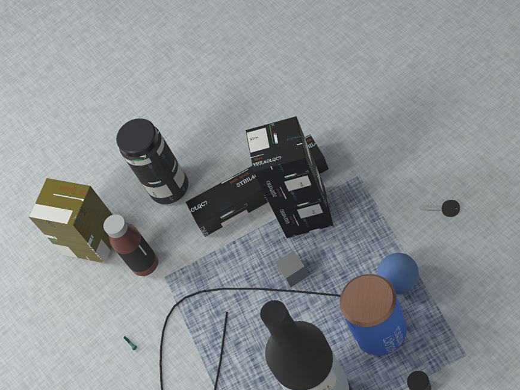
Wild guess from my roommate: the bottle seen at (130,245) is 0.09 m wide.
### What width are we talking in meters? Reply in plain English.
The bottle seen at (130,245) has a width of 0.04 meters.

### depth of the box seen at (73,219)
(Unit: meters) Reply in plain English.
The camera is separated from the box seen at (73,219) by 1.54 meters.

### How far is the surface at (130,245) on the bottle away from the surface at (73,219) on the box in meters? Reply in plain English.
The distance from the surface at (130,245) on the bottle to the surface at (73,219) on the box is 0.09 meters.

